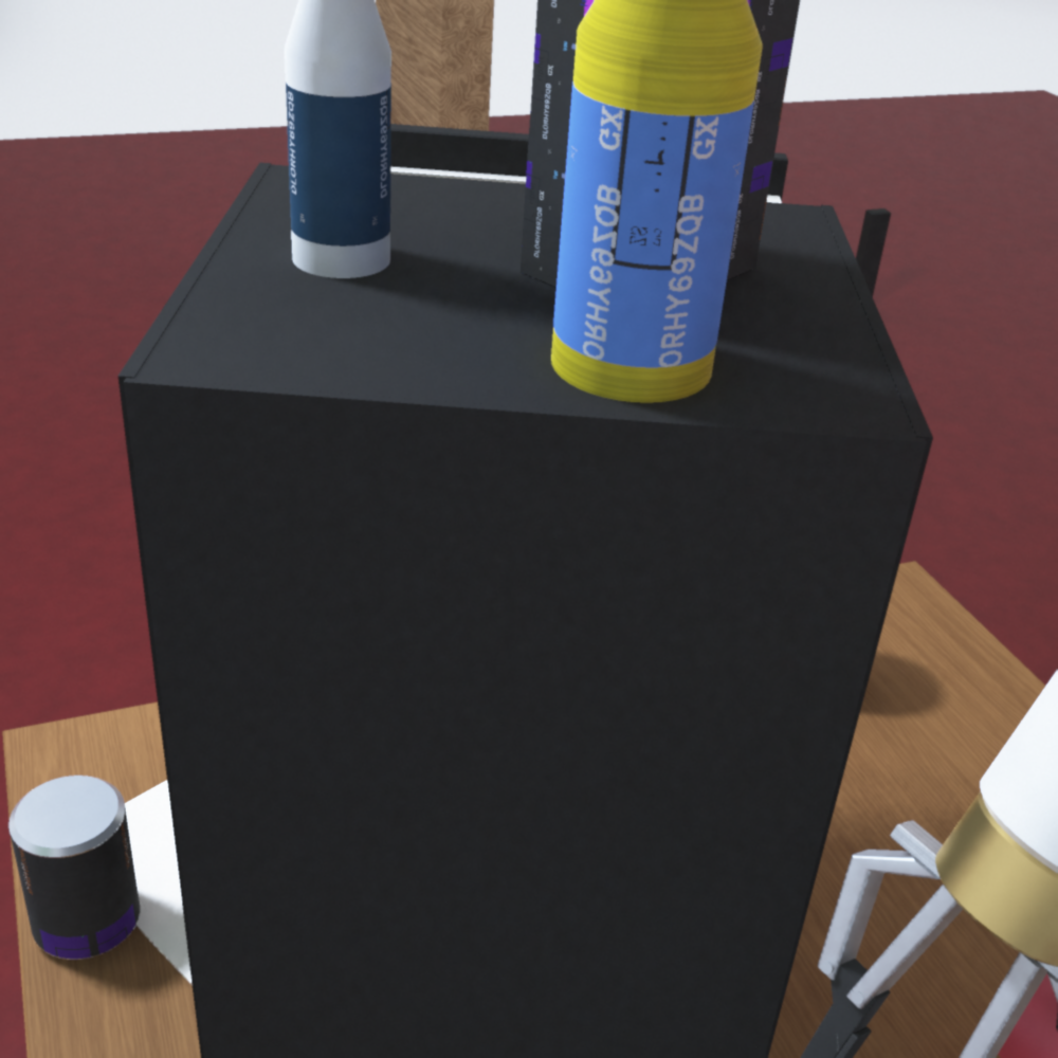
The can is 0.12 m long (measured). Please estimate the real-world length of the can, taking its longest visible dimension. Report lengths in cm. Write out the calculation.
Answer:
True span ≈ 12.0 cm, as given
There's nothing to calculate: the length is 12.0 cm.
